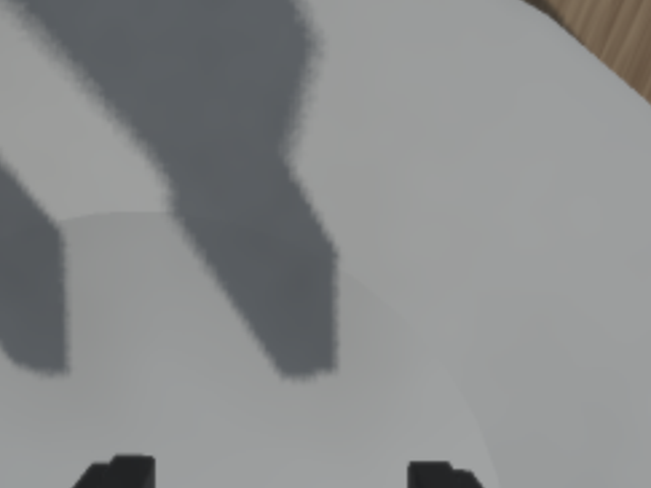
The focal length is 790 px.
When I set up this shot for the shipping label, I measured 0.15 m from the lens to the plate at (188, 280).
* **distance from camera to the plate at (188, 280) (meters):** 0.15
